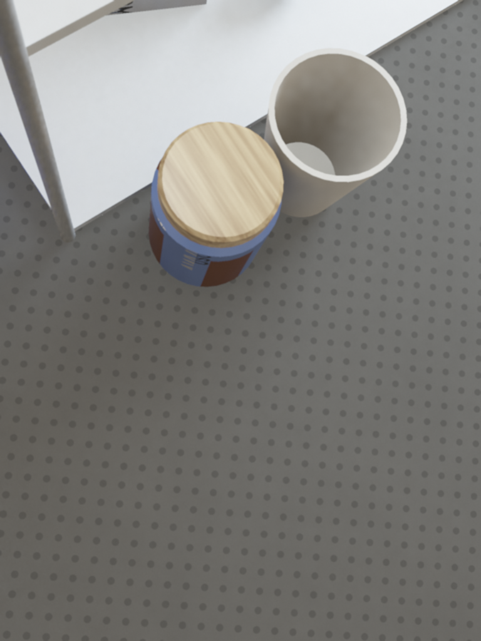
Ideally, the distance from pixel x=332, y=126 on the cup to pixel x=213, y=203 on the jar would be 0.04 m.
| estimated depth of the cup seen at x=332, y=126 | 0.46 m |
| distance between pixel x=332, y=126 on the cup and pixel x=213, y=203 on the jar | 0.13 m |
